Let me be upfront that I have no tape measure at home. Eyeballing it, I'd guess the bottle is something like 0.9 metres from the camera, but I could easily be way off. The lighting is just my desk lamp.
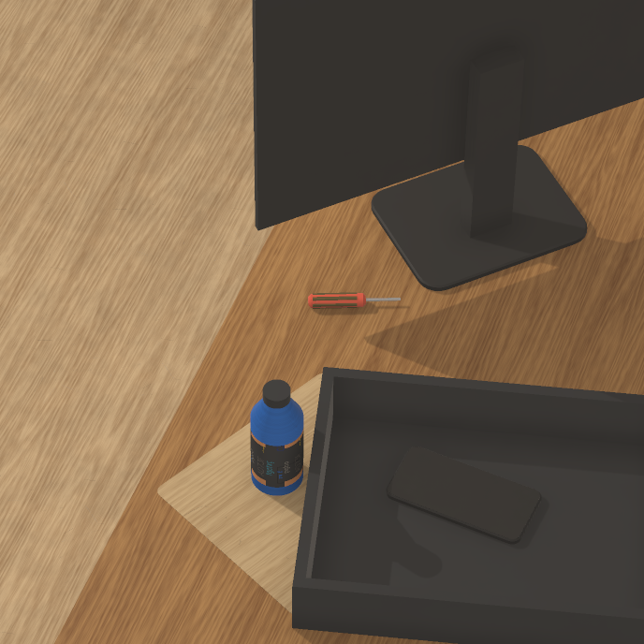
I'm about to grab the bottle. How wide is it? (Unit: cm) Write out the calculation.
Distance ≈ 330.1 cm
Edges: (251, 437), (302, 437)
Apparent size = 302 - 251 = 51 px
Focal length ≈ 3070 px
Real size = distance · apparent size / focal length = 330.1 · 51 / 3070 = 5.5 cm
